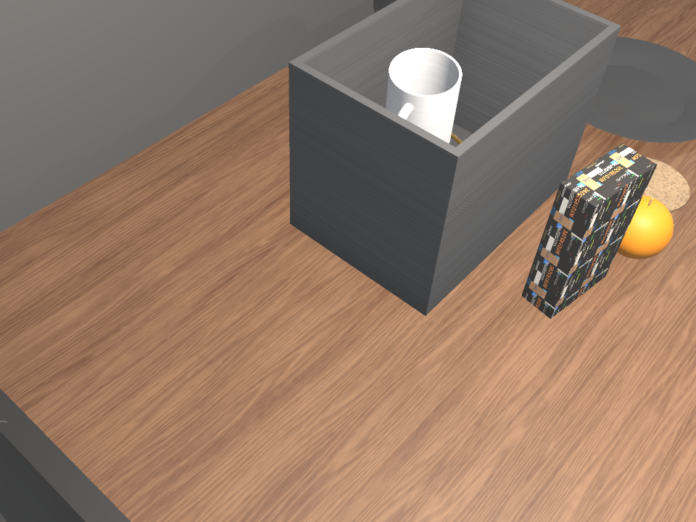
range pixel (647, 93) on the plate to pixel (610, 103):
67 mm
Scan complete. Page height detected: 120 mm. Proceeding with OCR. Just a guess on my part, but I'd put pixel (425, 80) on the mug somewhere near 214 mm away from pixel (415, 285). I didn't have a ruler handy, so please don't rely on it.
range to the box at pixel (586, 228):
708 mm
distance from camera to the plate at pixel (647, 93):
1097 mm
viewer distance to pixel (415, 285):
788 mm
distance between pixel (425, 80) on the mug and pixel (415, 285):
220 mm
